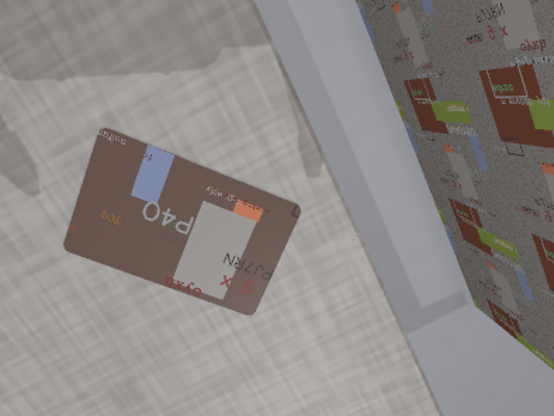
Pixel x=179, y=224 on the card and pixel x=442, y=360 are 126 cm apart.
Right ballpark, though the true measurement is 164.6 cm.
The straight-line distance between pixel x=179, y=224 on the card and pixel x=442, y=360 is 164.6 cm.
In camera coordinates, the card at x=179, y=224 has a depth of 22.9 cm.
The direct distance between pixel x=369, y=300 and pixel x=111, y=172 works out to 16 cm.
